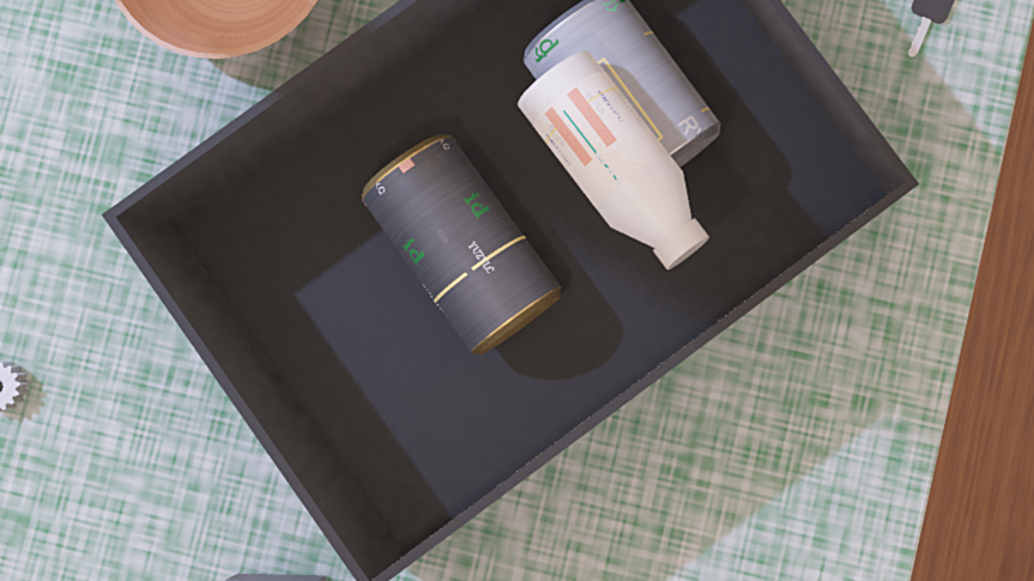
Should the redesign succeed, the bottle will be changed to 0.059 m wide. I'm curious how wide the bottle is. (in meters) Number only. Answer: 0.051
